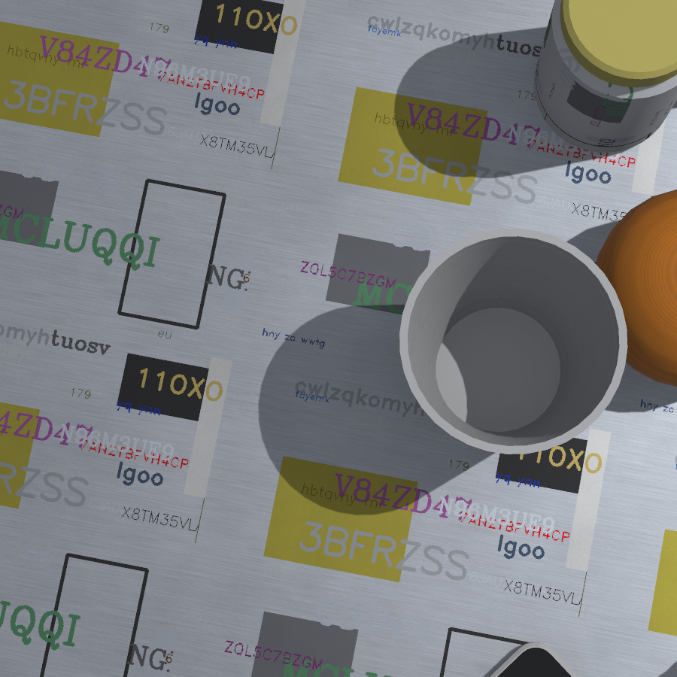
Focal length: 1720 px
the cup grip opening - 8 cm.
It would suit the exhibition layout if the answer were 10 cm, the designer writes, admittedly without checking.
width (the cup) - 8 cm.
